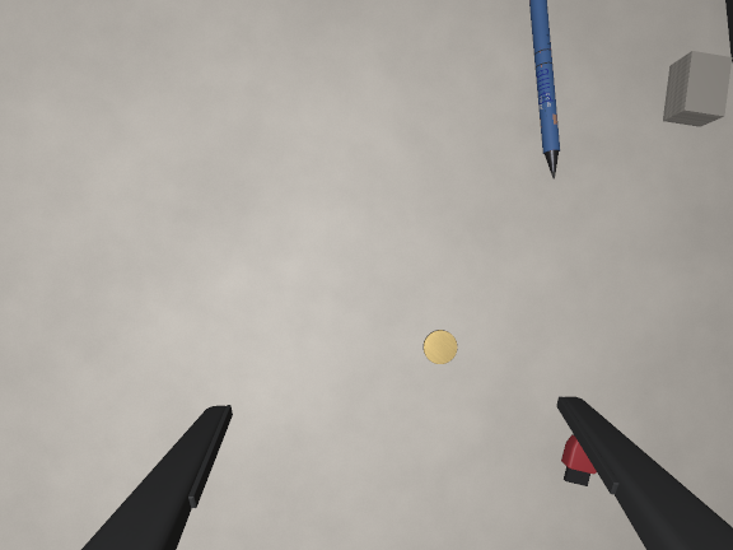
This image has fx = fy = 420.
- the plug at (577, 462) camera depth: 24.1 cm
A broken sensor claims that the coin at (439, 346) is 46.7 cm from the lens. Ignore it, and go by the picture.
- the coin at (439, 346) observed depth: 24.7 cm
